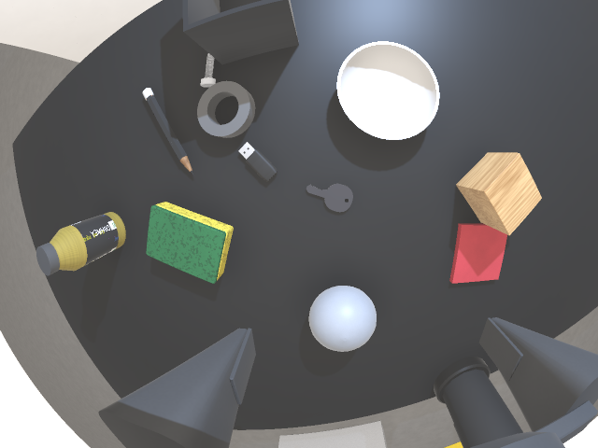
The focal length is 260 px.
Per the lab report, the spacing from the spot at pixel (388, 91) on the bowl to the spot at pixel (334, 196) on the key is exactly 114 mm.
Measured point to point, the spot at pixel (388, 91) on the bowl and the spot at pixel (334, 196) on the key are 114 mm apart.
